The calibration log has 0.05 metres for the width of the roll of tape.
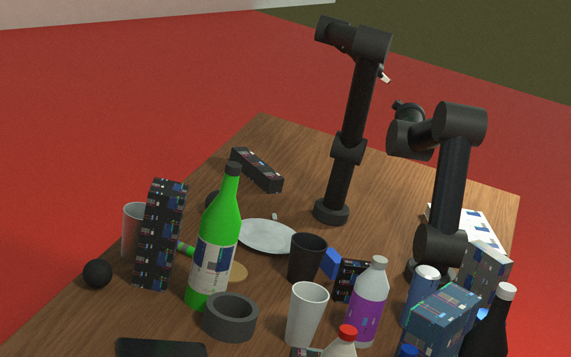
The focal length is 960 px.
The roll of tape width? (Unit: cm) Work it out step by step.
Real size: about 5.0 cm (given)
So the width is 5.0 cm.
